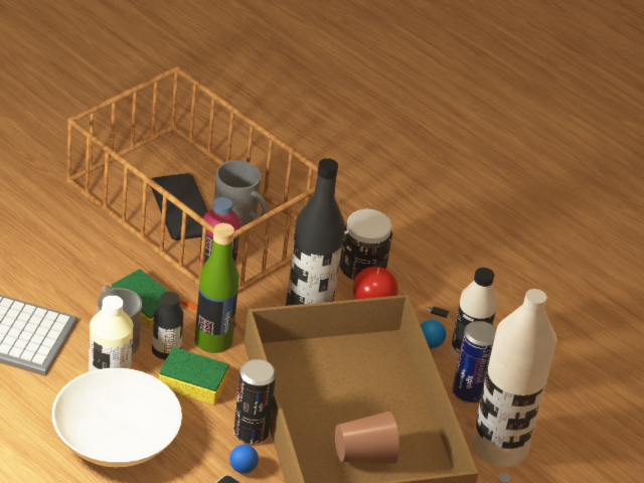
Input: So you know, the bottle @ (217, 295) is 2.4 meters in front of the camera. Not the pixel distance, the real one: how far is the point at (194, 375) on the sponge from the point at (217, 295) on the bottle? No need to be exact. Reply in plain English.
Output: 0.1 meters
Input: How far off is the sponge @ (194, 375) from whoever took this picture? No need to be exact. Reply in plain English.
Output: Depth: 2.4 meters.
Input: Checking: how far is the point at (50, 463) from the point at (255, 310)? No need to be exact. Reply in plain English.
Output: Straight line: 0.3 meters.
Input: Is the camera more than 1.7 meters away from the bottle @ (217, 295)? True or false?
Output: True.
